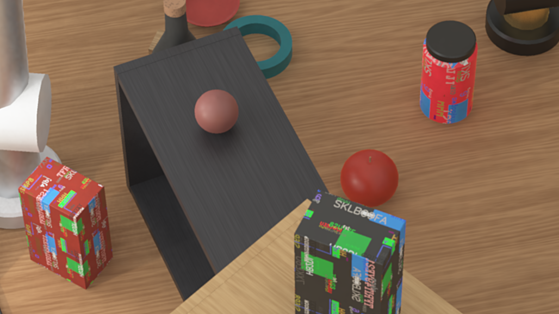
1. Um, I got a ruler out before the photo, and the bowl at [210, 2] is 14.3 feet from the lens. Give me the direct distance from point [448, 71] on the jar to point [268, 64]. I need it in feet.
1.3 feet
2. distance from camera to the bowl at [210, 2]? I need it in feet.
14.3 feet
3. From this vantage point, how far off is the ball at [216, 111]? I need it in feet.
12 feet
